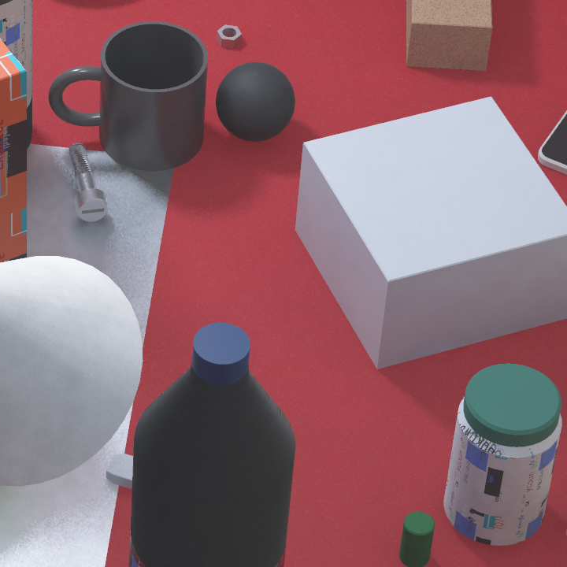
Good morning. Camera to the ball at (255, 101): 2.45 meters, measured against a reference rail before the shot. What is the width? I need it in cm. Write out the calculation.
Depth ≈ 245.0 cm (as stated)
Edge pixels: (216, 101), (294, 101)
Size in pixels = 294 − 216 = 78 px
Focal length ≈ 2900 px
Physical size = depth × size in pixels ÷ focal length = 245.0 × 78 ÷ 2900 = 6.6 cm
